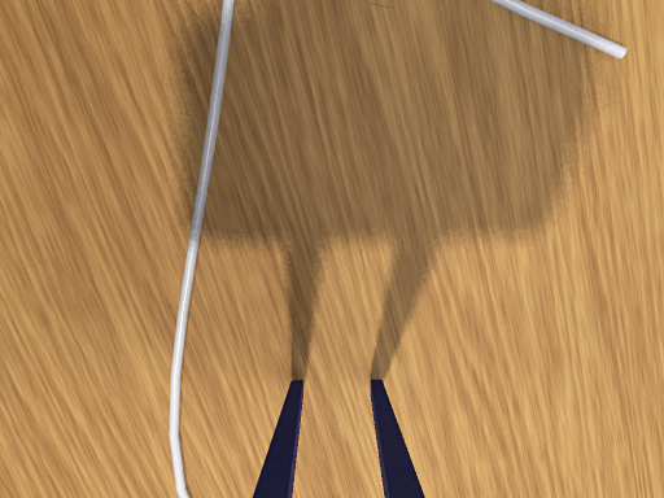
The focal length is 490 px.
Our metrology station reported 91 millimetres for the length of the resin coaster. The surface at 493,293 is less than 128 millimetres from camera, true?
no

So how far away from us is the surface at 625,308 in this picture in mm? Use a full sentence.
The scene depth at the surface at 625,308 is 159 millimetres.

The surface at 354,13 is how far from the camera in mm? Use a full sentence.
The camera sees the surface at 354,13 at a depth of 137 millimetres.

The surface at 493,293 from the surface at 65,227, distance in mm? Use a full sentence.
Measured point to point, the surface at 493,293 and the surface at 65,227 are 135 millimetres apart.

